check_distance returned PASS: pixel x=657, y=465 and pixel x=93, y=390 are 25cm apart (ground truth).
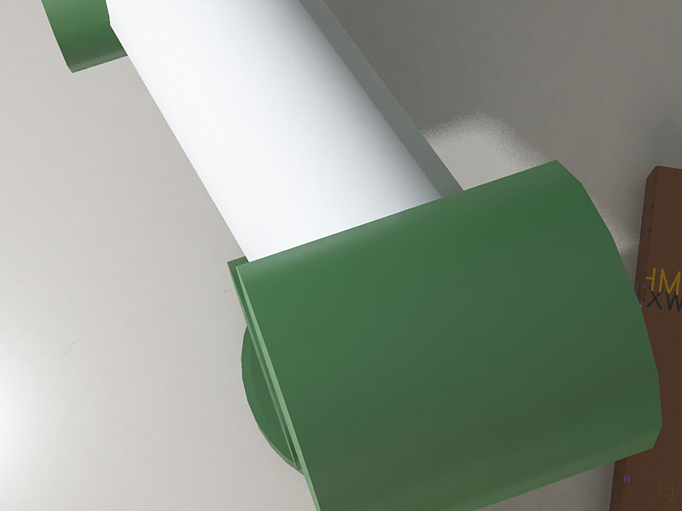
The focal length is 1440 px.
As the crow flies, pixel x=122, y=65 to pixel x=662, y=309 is 27cm.
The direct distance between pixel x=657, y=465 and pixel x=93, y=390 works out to 25cm.
